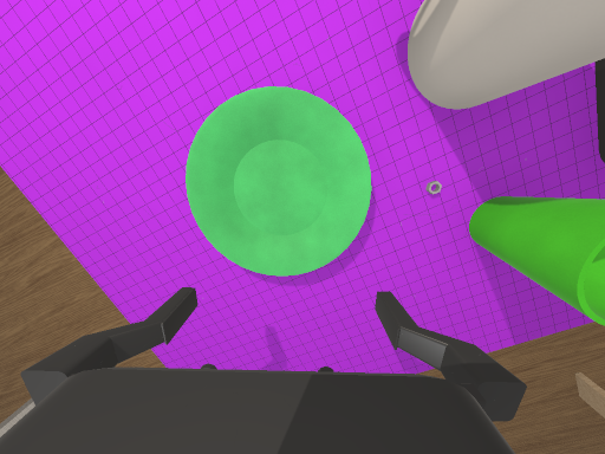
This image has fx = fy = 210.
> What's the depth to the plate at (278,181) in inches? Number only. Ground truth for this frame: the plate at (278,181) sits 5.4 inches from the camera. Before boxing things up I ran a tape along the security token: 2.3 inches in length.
5.4
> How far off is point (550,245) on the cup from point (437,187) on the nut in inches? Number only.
2.3
